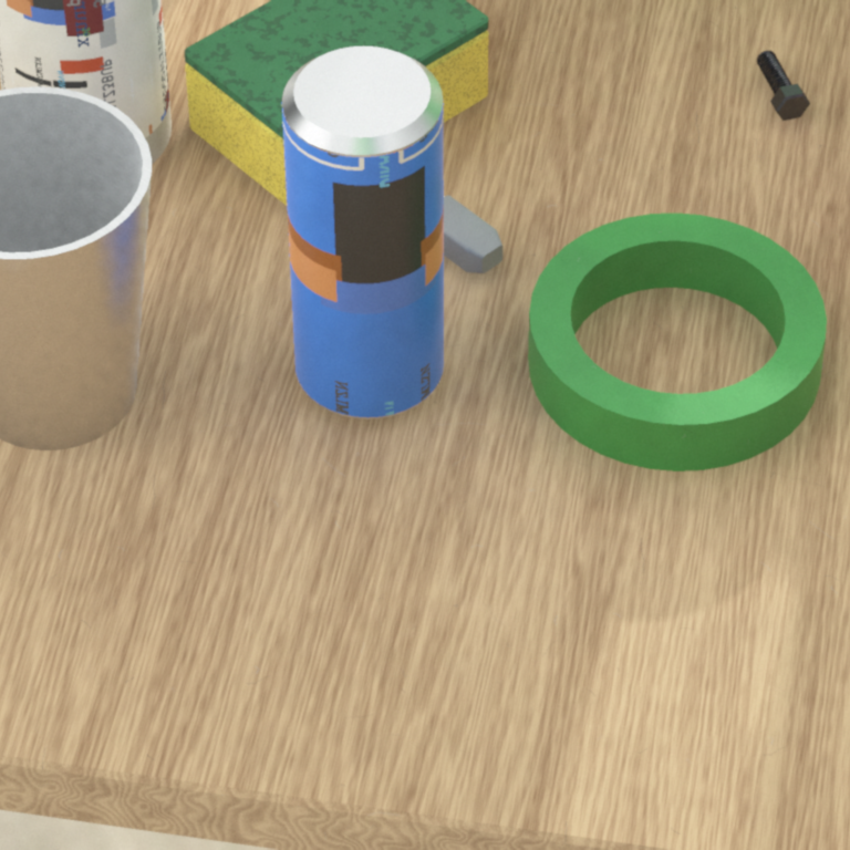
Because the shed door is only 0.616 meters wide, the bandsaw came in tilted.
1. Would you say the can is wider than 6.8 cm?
no
